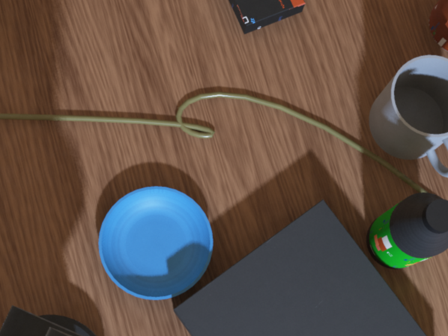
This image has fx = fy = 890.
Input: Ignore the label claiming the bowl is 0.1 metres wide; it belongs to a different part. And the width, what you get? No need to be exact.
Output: Roughly 0.12 metres.
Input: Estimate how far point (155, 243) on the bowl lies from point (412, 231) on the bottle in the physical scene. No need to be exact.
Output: Looks like 0.28 metres.
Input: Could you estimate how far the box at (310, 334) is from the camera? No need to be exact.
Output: Maybe 0.9 metres.
